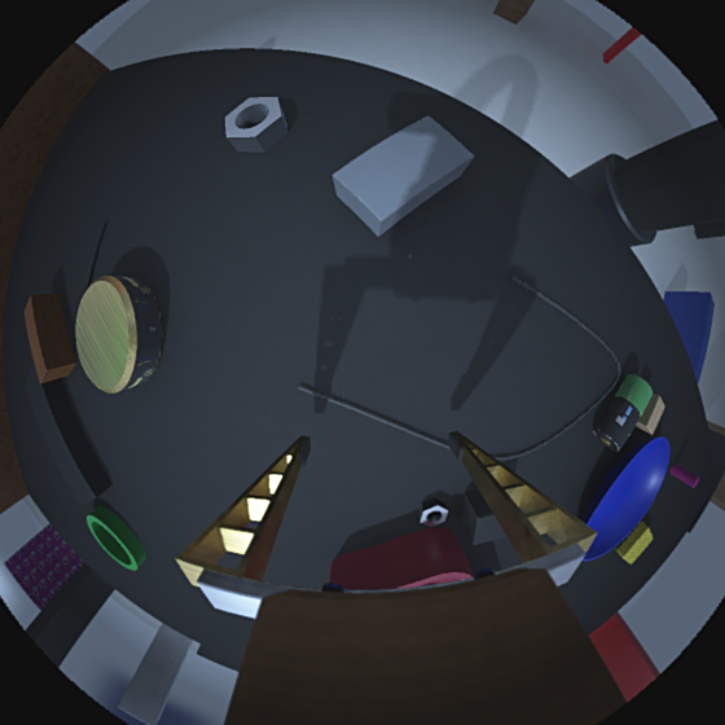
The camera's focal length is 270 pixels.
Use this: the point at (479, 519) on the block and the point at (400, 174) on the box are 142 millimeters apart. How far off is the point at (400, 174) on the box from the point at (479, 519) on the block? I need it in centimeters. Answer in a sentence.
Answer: The vector from the point at (479, 519) on the block to the point at (400, 174) on the box has a length of 14.2 cm.
